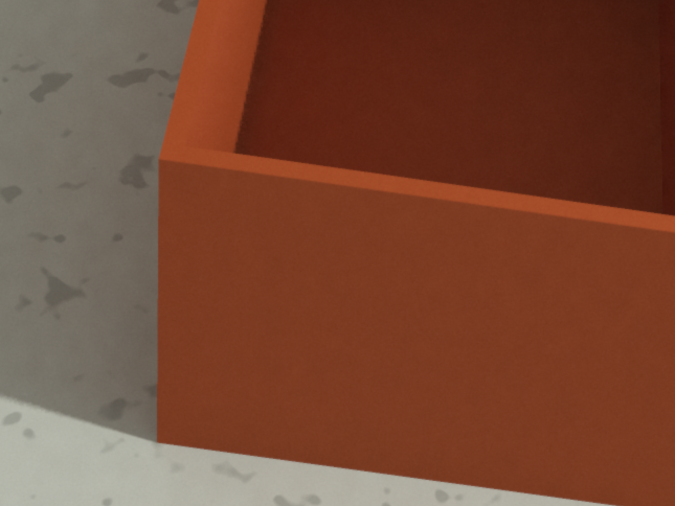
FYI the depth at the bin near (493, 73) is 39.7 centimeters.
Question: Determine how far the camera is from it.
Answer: 39.7 centimeters

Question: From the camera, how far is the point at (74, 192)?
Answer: 36.6 centimeters

